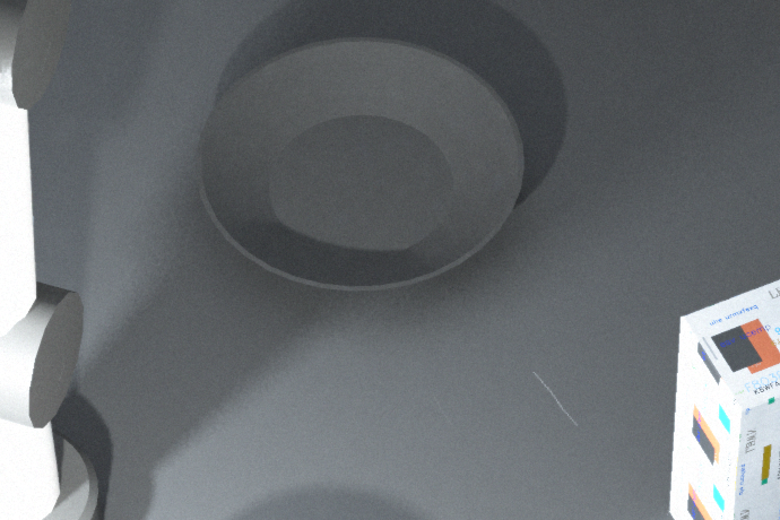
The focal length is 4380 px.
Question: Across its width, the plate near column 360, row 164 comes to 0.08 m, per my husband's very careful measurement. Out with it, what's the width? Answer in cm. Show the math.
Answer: Actual size ≈ 8.0 cm (as stated)
So the width is 8.0 cm.
